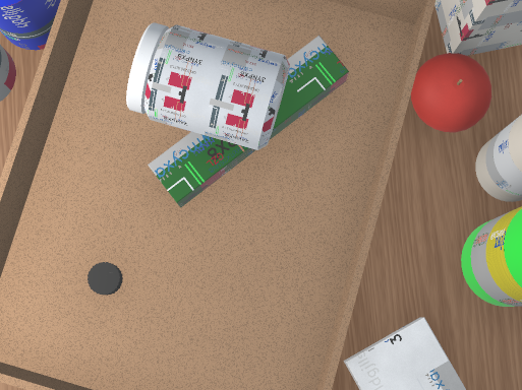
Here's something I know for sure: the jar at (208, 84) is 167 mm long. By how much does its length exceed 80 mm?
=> 87 mm
